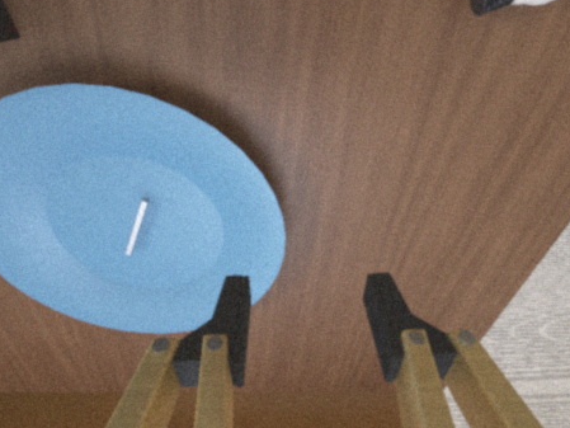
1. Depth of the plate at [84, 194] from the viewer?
20.3 centimeters
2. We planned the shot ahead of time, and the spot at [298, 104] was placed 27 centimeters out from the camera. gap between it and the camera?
27 centimeters
